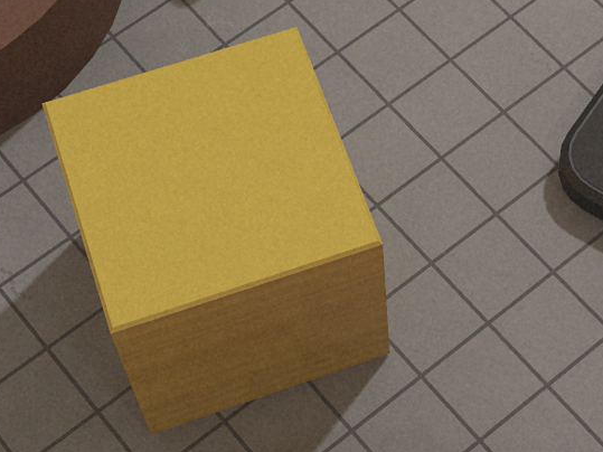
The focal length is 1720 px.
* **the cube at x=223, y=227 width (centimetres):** 4.3
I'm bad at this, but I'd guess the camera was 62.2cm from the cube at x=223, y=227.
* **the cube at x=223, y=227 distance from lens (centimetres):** 26.9
